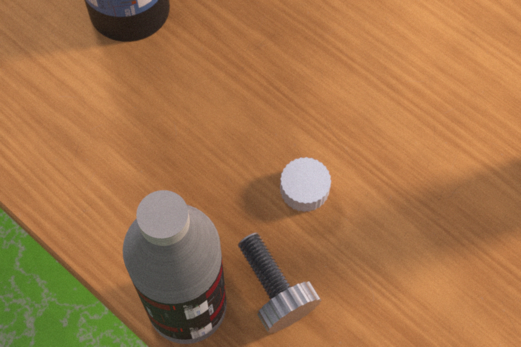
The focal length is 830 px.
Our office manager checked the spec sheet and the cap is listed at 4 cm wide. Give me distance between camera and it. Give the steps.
True span = 4.0 cm (your figure)
Endpoints: (280, 180), (330, 188)
Span in pixels = sqrt((330 - 280)**2 + (188 - 180)**2) = 51 px
Distance from the camera = focal length * true span / span in pixels = 830 * 4.0 / 51 = 65.1 cm
